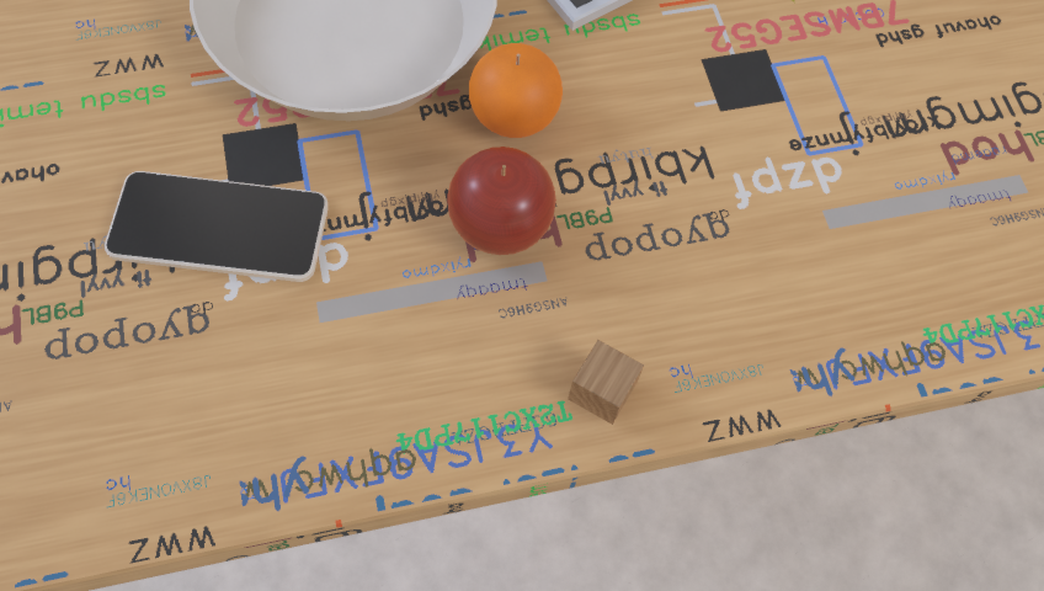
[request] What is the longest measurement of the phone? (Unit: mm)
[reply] 151 millimeters.
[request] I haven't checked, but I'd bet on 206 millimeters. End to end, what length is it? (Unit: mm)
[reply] 151 millimeters.
